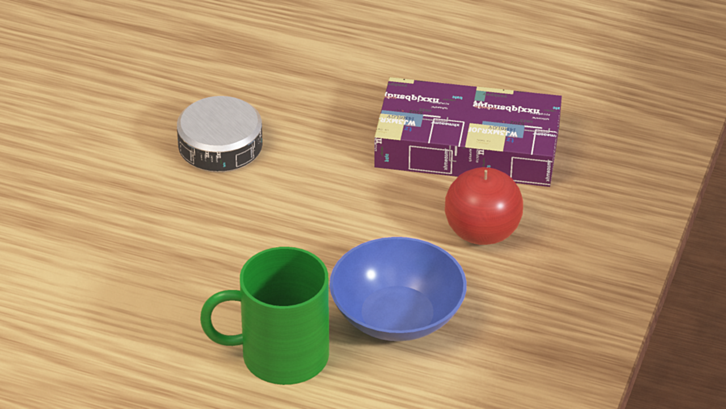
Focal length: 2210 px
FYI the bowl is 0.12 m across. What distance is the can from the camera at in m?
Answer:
2.11 m
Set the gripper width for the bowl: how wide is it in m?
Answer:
0.12 m
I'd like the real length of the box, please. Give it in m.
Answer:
0.17 m
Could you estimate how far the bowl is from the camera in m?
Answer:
2 m
